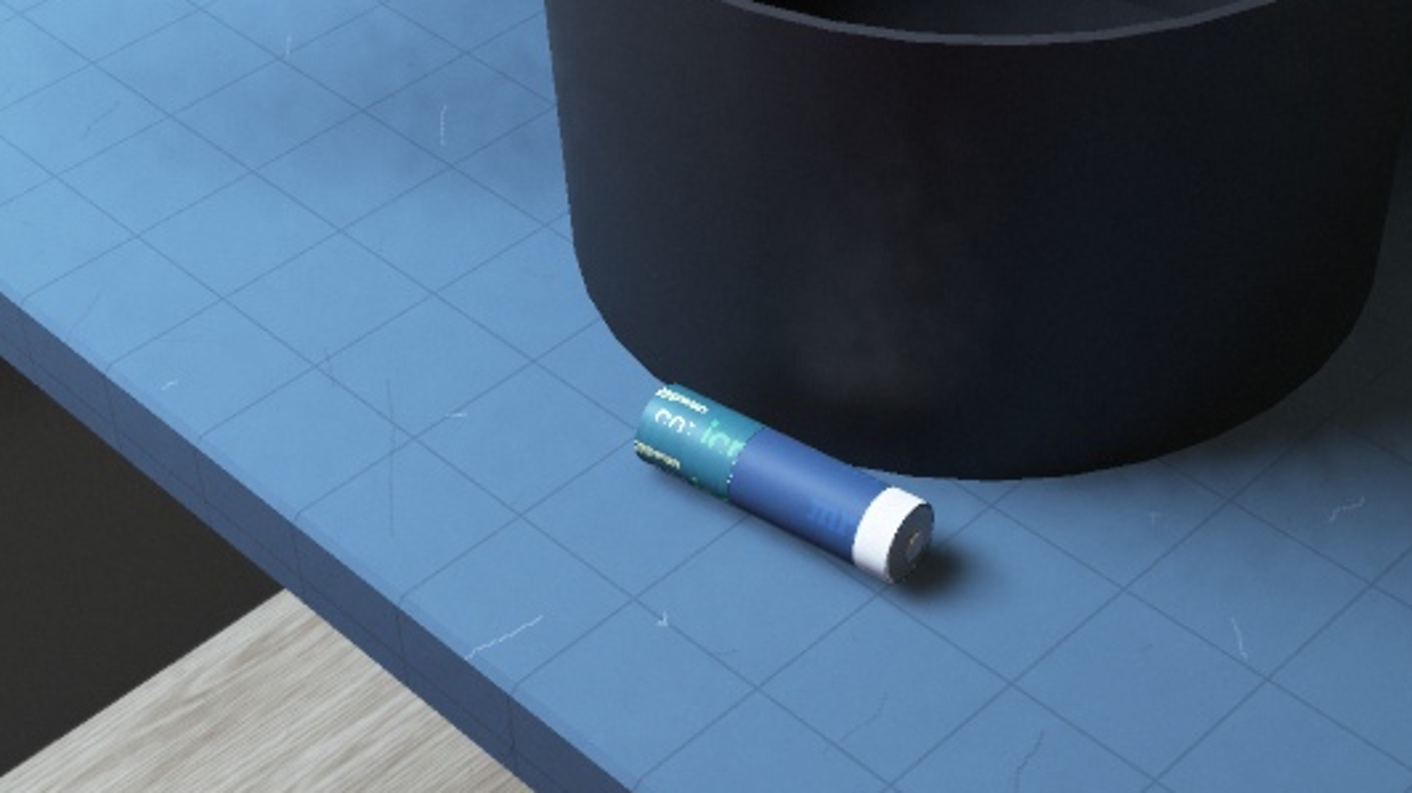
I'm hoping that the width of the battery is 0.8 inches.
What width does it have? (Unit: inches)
0.7 inches.
